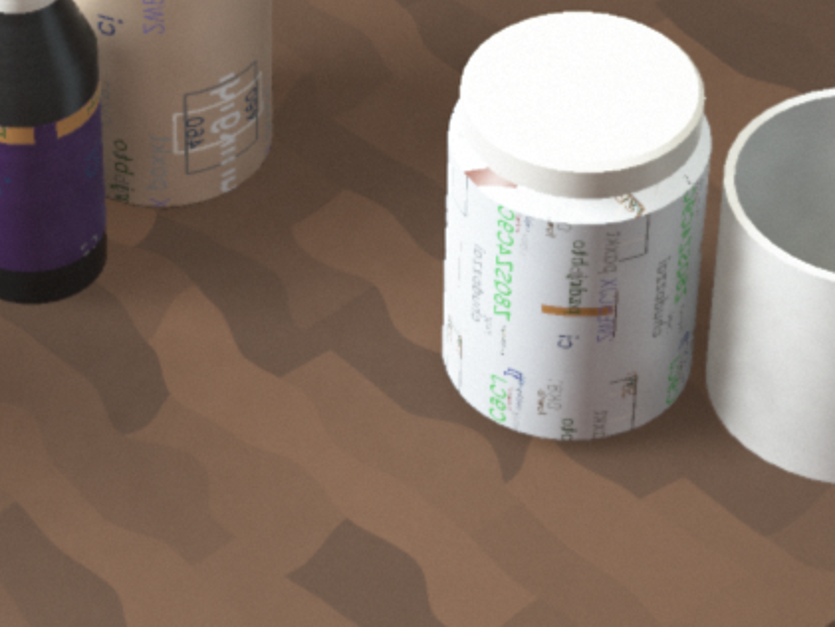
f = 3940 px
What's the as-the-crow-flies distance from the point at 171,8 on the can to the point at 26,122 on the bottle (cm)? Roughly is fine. About 6 centimeters.
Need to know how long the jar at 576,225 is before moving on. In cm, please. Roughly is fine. About 13 centimeters.
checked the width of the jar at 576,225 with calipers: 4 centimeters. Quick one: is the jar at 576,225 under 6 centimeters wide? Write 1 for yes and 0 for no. 1
